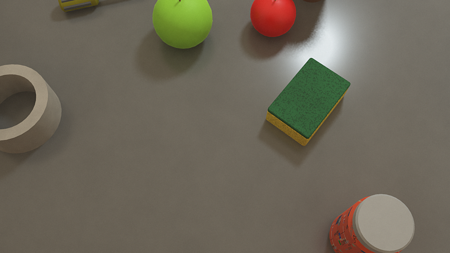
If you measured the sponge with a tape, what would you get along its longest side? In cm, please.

10.3 centimeters

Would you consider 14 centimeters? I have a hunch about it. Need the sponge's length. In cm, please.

10.3 centimeters

